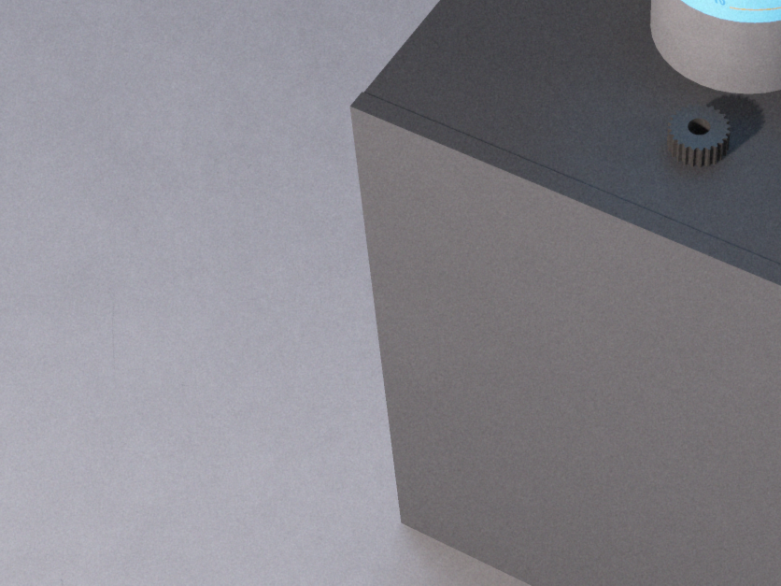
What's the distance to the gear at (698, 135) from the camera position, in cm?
82.1 cm

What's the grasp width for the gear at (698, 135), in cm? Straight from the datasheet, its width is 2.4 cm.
2.4 cm

